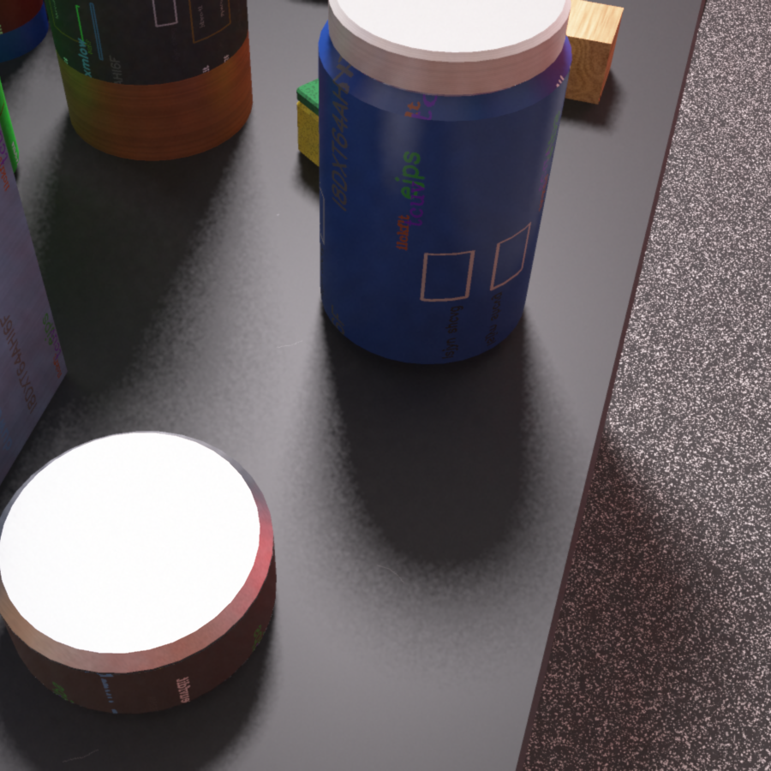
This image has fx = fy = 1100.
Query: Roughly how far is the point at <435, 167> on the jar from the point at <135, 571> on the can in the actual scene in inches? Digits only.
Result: 6
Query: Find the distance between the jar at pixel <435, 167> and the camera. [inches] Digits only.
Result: 13.4
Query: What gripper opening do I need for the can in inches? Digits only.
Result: 3.2
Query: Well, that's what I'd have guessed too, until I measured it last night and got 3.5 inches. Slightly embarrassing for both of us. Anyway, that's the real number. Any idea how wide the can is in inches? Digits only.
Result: 3.5
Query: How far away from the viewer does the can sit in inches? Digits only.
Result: 13.6
